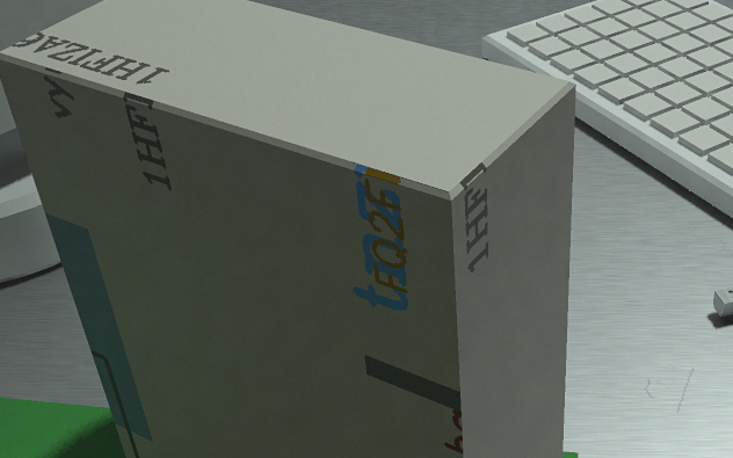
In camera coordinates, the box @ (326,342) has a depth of 19.1 cm.
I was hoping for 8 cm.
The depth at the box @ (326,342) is 19.1 cm.
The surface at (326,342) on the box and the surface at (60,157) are 6.1 cm apart.
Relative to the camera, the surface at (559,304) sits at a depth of 20.3 cm.
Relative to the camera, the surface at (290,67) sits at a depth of 19.1 cm.
